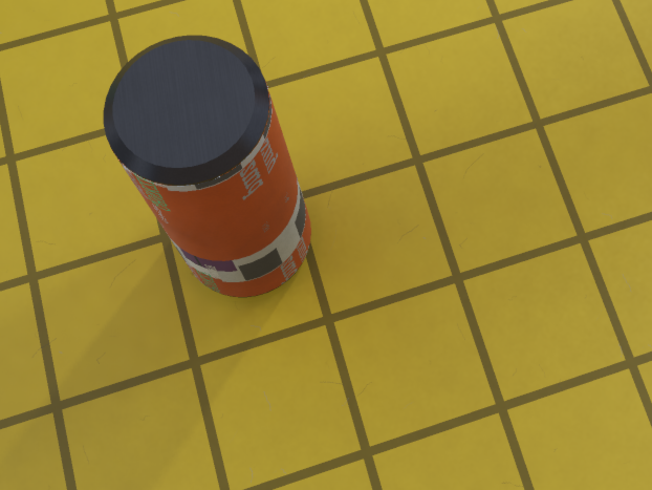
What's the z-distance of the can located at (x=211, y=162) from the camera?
Around 38 cm.

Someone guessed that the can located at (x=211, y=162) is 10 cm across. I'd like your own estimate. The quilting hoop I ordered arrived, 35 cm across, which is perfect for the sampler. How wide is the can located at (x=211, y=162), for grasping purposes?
Around 5.2 cm.

